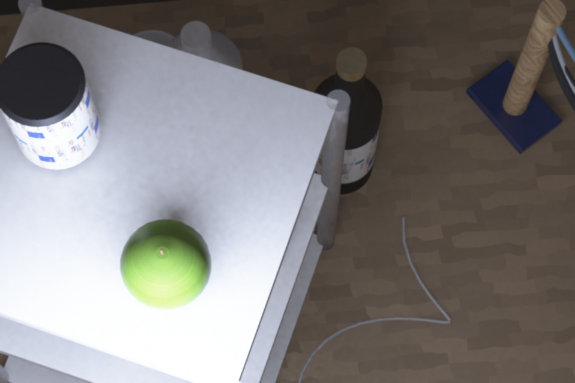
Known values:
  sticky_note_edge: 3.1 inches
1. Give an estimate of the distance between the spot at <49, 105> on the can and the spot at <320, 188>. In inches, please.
15.4 inches
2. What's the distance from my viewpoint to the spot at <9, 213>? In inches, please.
48 inches
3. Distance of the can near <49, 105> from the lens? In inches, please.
44.6 inches
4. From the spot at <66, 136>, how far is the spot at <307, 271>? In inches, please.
20.9 inches
